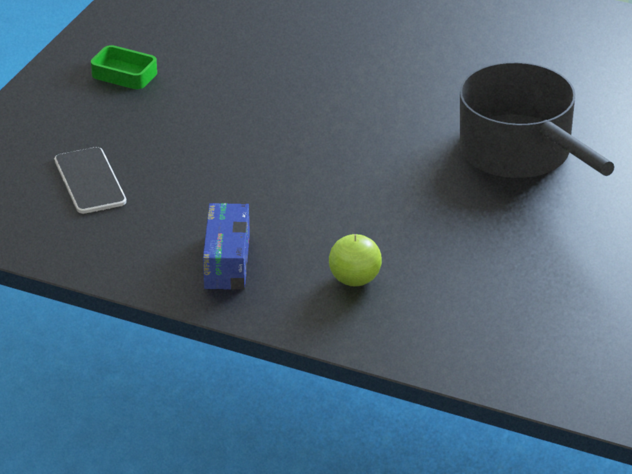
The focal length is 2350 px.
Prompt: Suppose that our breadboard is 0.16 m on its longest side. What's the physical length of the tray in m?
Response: roughly 0.1 m

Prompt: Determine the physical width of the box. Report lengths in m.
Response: roughly 0.06 m

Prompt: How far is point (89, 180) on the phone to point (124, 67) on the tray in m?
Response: roughly 0.31 m

